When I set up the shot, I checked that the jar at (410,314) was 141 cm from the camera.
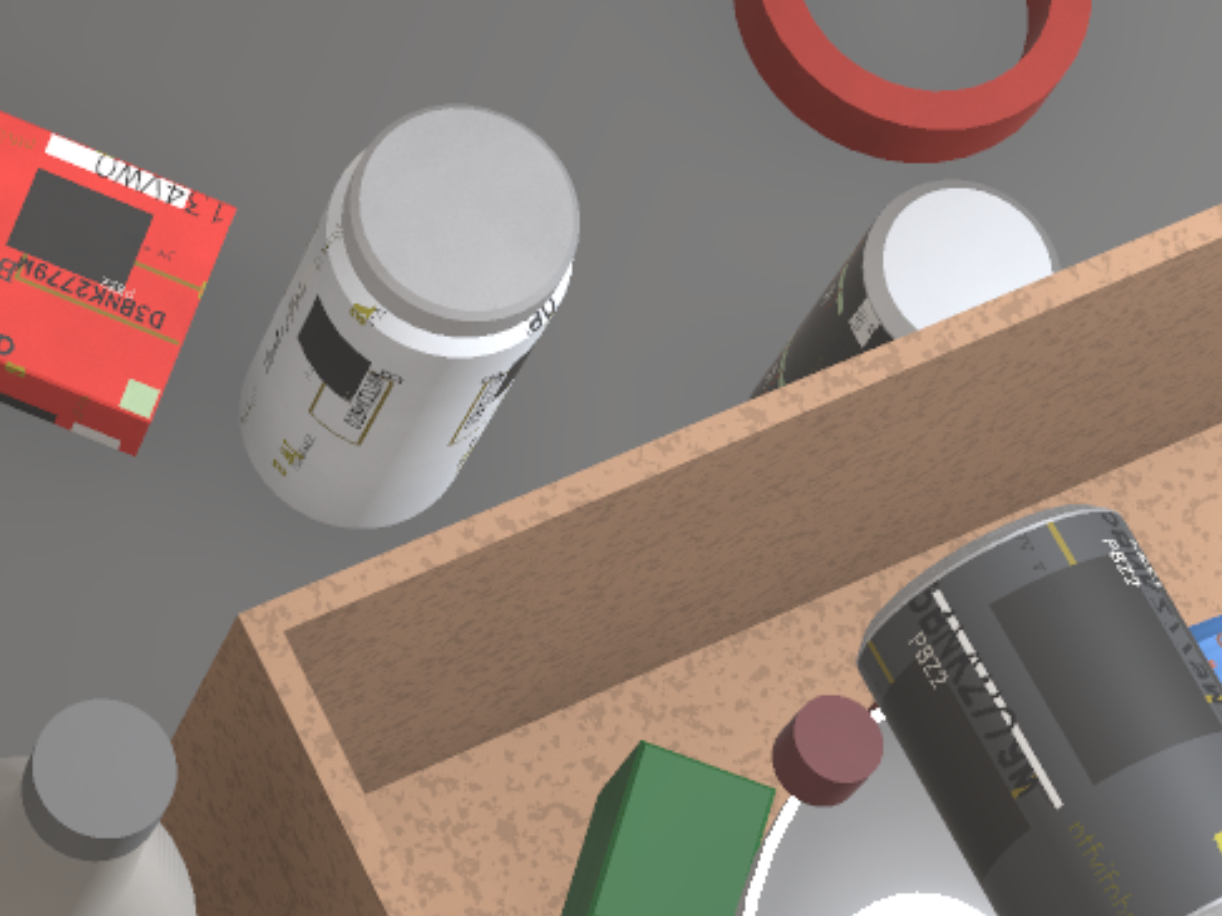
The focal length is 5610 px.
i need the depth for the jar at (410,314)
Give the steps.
Distance ≈ 141.0 cm (as stated)
So the depth is 141.0 cm.
